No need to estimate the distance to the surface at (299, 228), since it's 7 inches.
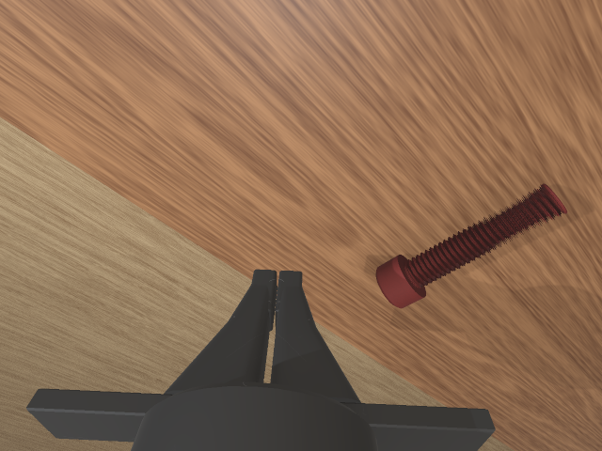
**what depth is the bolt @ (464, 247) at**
6 inches

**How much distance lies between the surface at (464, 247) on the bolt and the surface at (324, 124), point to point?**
3 inches

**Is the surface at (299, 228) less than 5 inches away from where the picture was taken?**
no

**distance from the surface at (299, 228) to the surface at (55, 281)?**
52 inches

